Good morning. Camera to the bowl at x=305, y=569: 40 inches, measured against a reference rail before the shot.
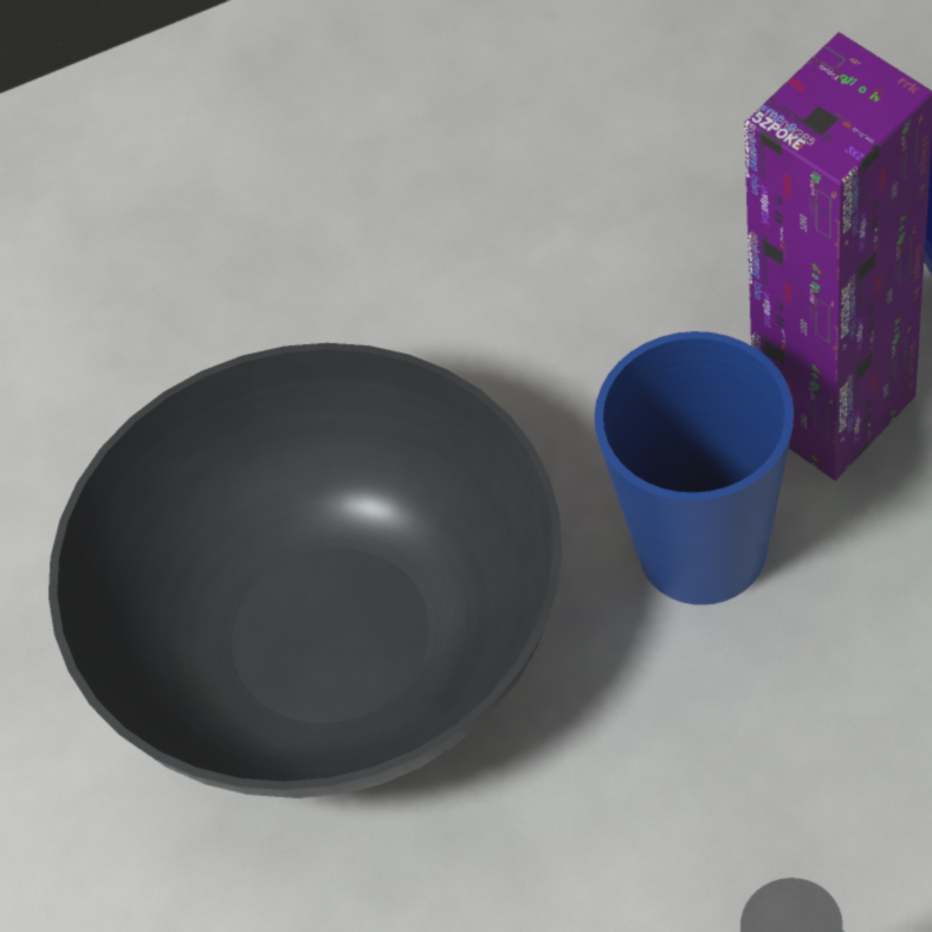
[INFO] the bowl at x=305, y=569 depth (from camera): 40 inches
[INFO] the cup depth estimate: 39.7 inches
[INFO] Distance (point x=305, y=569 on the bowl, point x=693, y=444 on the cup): 5.8 inches
